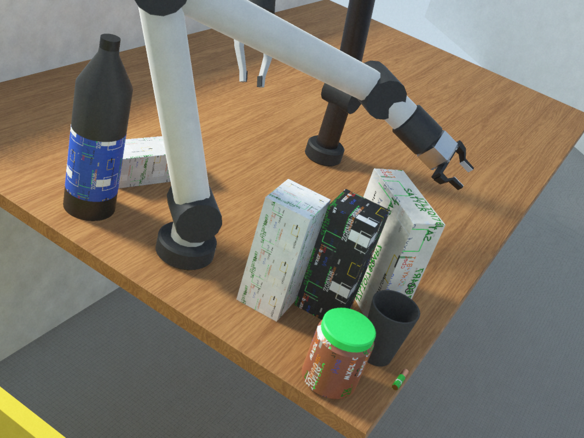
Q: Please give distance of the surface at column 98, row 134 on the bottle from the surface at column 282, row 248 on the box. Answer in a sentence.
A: It's about 344 millimetres.
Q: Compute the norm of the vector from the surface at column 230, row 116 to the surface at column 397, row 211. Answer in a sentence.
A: That's roughly 685 millimetres.
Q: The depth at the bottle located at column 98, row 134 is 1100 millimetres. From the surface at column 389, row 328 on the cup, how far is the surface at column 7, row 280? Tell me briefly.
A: Straight line: 1185 millimetres.
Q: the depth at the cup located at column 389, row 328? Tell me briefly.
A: 1026 millimetres from the camera.
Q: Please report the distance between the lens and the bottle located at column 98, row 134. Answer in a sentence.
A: The depth is 1100 millimetres.
